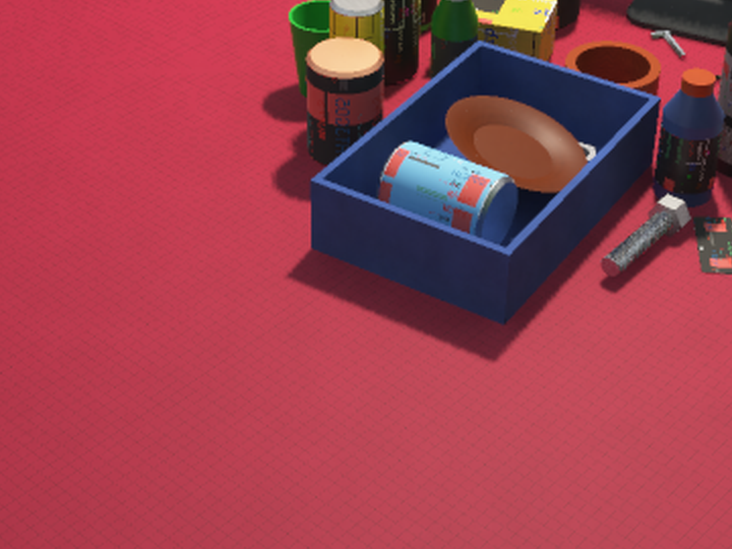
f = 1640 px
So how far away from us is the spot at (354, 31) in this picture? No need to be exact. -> 1.6 meters.
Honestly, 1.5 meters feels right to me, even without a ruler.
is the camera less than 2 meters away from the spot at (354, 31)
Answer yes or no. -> Yes.
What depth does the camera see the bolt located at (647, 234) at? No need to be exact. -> 1.5 meters.
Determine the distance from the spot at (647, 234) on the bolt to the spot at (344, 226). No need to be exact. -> 0.3 meters.
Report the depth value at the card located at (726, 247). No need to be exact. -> 1.5 meters.
